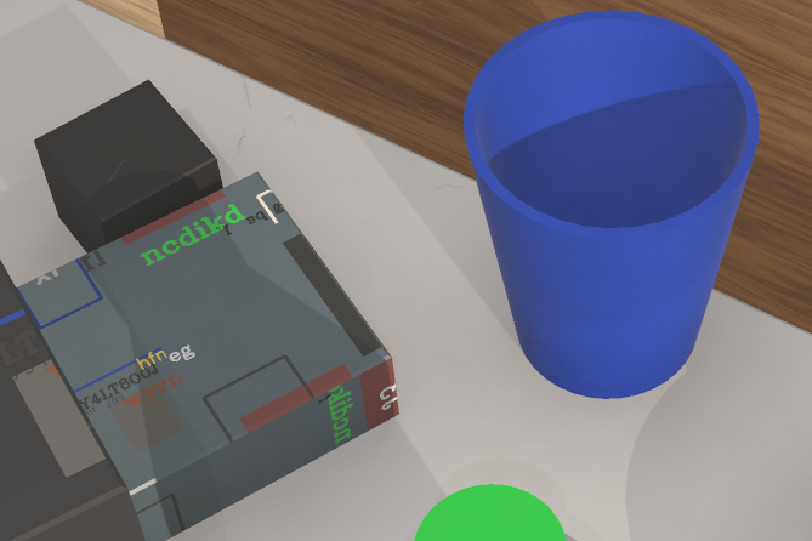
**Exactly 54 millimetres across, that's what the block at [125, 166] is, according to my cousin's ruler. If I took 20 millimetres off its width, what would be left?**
That would be 34 millimetres.

